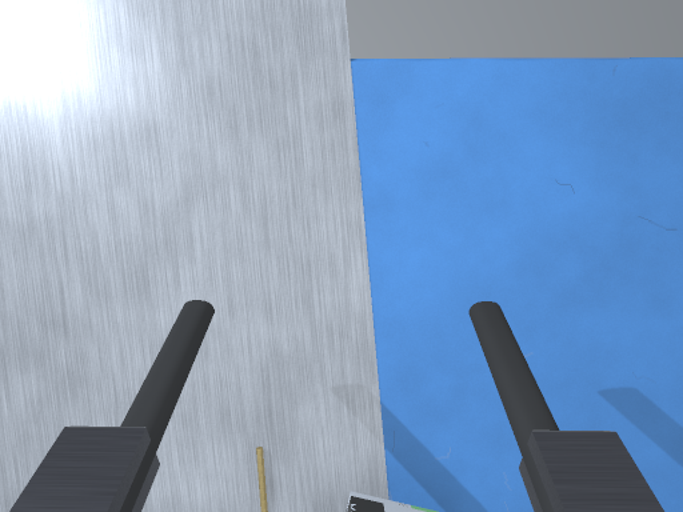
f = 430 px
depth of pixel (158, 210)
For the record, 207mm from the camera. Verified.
207mm
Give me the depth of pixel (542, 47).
roughly 893mm
